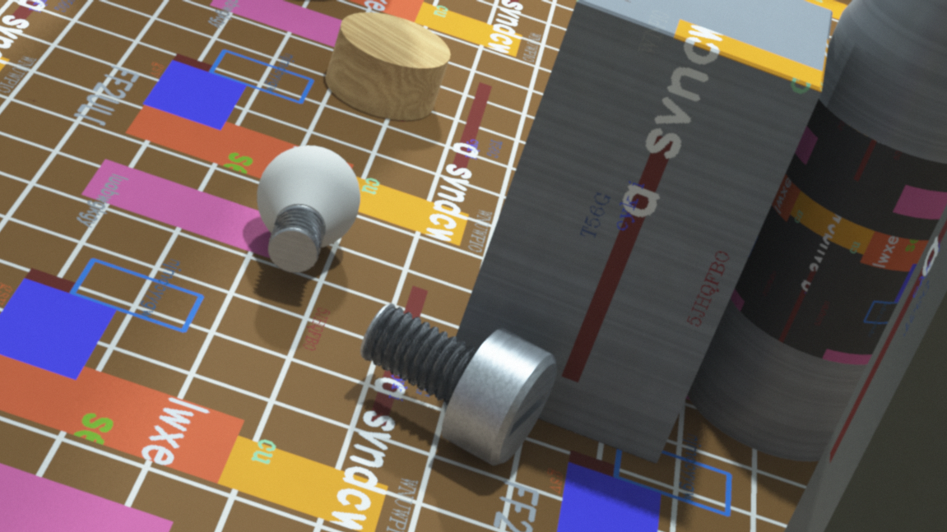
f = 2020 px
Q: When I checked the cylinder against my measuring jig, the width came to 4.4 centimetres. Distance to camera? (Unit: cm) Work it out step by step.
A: Real size = 4.4 cm, as given
Opposite edges: (333, 50), (441, 82)
Size in pixels = √((441 − 333)² + (82 − 50)²) = 113 px
Distance from the camera = focal length × real size / size in pixels = 2020 × 4.4 / 113 = 78.7 cm
